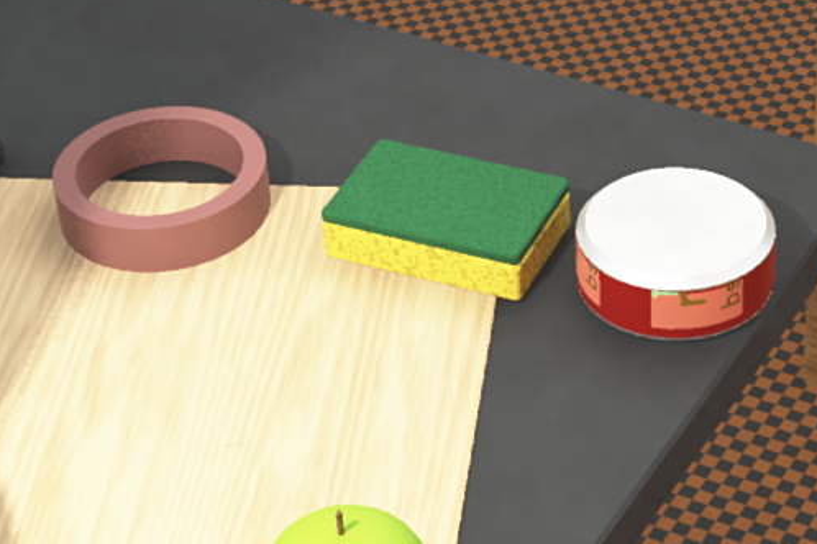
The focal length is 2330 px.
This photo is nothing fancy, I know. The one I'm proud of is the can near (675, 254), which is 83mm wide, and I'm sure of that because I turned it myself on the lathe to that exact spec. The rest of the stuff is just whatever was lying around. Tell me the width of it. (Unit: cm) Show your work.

Real size ~ 8.3 cm (from the question)
No estimate is needed, so the answer is 8.3 cm.
